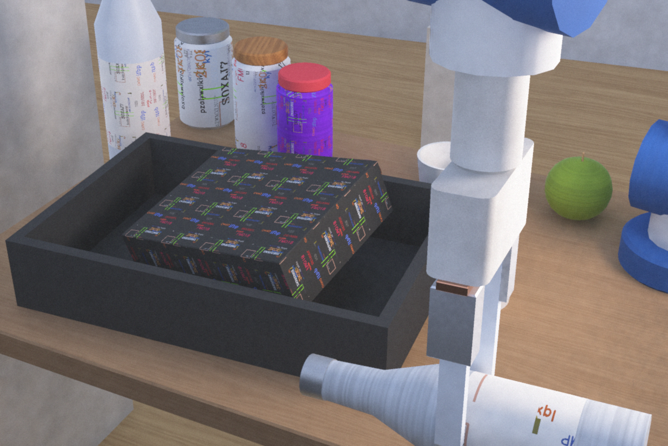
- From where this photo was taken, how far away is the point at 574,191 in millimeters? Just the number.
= 1096
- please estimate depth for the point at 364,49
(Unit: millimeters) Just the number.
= 3439
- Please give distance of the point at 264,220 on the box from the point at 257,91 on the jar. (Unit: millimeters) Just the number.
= 332
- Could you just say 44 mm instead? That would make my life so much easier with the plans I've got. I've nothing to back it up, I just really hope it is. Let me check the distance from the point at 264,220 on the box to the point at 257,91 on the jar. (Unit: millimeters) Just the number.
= 332
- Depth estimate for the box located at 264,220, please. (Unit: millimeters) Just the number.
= 926
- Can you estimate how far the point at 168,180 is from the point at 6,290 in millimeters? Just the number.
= 237
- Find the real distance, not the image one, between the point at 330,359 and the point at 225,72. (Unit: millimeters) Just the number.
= 688
